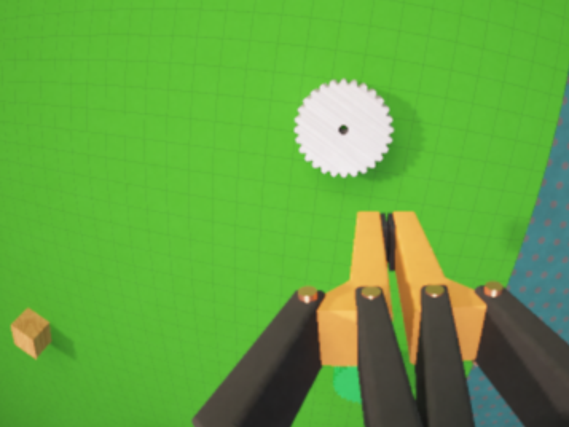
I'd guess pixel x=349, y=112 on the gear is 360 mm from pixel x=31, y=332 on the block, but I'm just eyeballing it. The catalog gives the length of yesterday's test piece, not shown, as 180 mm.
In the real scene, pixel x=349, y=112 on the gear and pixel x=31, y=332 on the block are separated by 358 mm, point to point.
